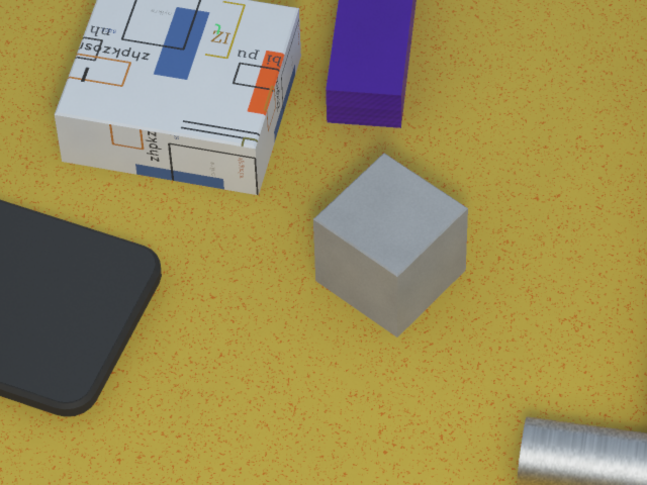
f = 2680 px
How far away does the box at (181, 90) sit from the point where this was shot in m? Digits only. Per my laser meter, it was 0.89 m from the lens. 0.89
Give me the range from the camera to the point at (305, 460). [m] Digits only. 0.835
